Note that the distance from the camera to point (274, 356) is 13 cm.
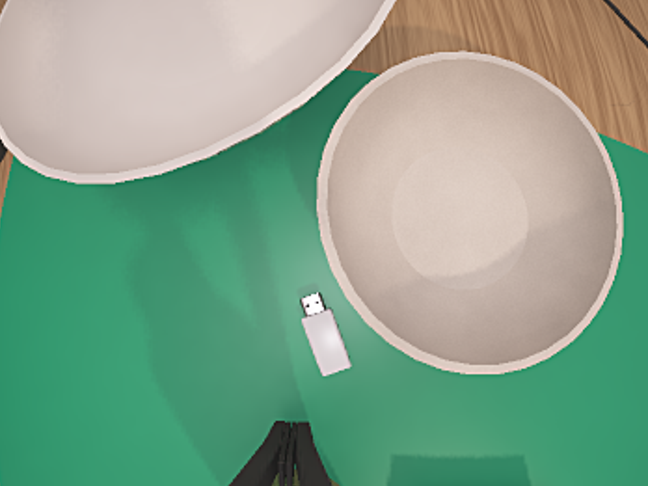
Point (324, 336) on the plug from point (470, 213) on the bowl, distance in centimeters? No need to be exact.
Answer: 6 cm
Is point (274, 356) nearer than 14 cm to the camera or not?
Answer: yes
